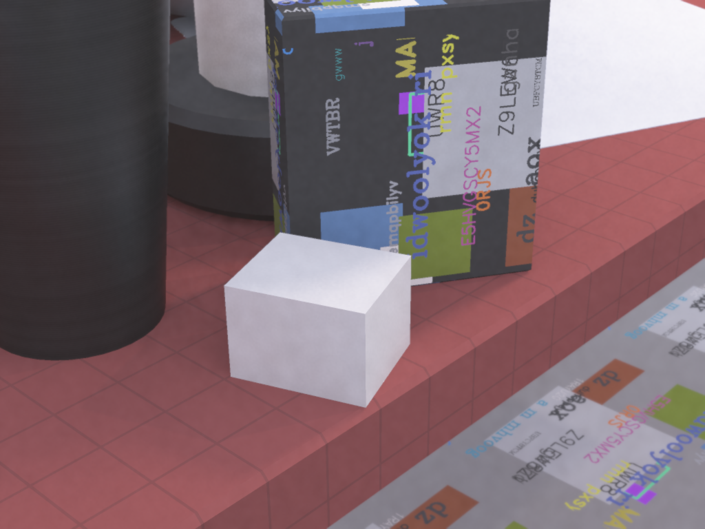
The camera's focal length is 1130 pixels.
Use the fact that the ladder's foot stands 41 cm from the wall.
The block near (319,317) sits 27.2 cm from the camera.
